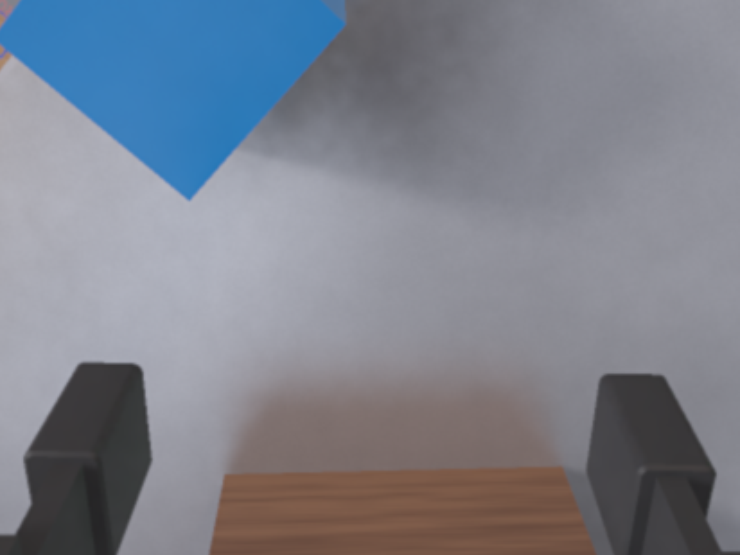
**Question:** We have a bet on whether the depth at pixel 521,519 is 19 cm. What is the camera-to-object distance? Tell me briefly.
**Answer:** About 24.3 cm.

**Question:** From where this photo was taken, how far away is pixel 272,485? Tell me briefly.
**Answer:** It's about 25.8 cm away.

